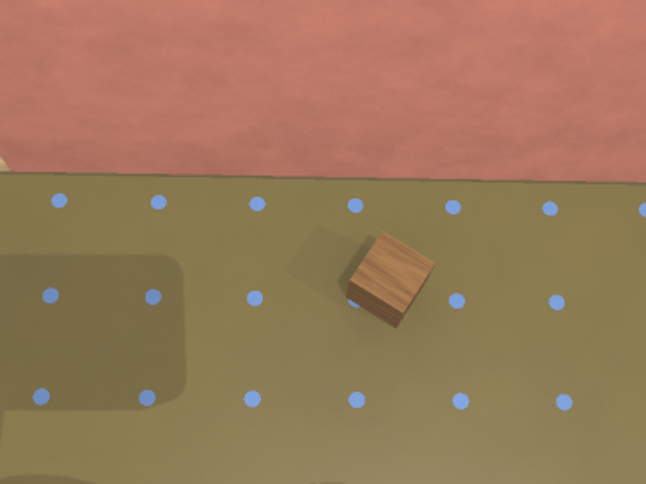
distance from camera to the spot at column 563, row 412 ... 32.1 centimetres
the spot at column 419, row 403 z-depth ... 32 centimetres
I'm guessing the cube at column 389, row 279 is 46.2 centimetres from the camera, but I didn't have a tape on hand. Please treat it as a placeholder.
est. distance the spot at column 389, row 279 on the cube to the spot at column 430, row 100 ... 74.6 centimetres
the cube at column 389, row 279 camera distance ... 31.2 centimetres
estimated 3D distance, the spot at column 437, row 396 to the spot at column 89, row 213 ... 13.8 centimetres
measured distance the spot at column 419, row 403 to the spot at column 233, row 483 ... 6.8 centimetres
